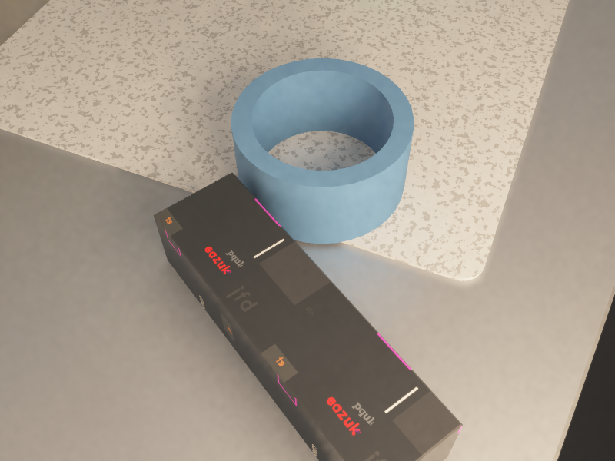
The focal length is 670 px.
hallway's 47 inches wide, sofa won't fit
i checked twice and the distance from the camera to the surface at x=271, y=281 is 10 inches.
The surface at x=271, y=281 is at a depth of 10 inches.
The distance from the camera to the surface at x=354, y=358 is 9.2 inches.
